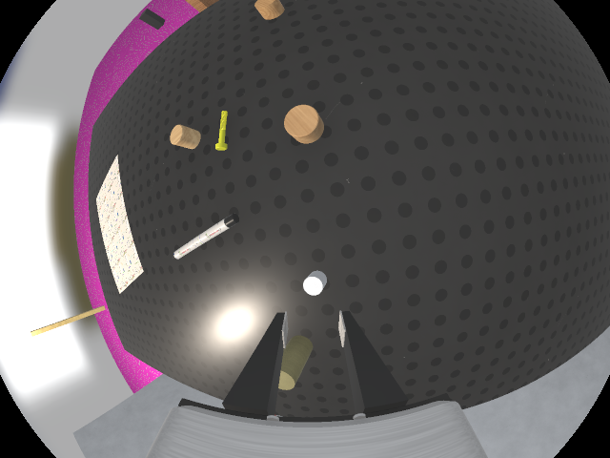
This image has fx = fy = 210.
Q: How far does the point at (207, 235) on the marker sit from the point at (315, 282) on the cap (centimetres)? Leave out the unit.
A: 14.8
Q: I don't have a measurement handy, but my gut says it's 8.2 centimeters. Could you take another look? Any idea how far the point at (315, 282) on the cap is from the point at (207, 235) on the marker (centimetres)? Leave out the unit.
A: 14.8
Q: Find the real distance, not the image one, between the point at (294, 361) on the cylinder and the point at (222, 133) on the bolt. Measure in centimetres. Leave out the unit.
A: 27.5
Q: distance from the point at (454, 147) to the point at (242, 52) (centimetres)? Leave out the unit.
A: 30.7
